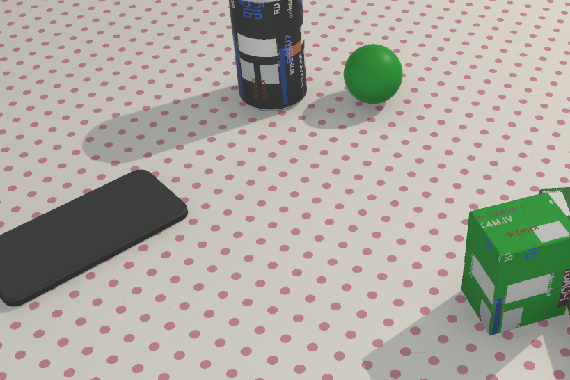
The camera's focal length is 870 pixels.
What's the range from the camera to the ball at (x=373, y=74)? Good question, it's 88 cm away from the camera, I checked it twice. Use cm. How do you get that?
Depth ≈ 88.0 cm (from the question)
Answer: 88.0 cm
